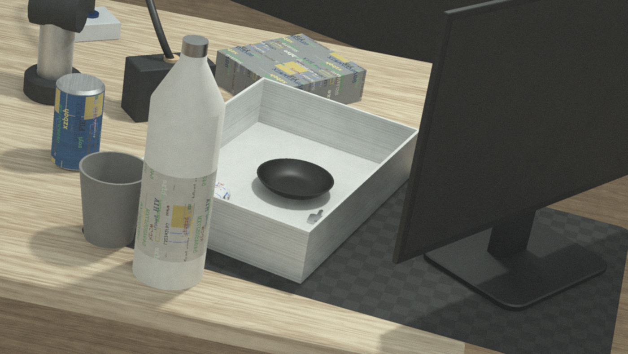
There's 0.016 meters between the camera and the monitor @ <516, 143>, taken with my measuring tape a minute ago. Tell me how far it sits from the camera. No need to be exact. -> About 1.8 meters, going by the photo. Is 0.016 meters a typo?
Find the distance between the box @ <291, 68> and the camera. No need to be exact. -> 2.2 meters
